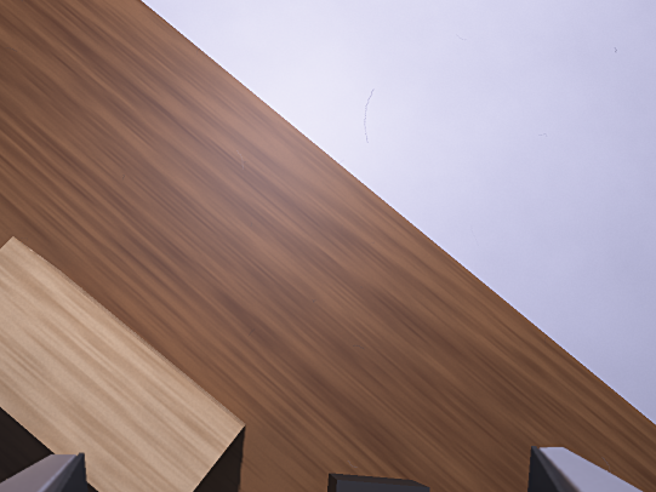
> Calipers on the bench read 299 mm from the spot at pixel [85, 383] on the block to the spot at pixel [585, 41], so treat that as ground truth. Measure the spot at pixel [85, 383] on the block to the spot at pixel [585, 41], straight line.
299 mm
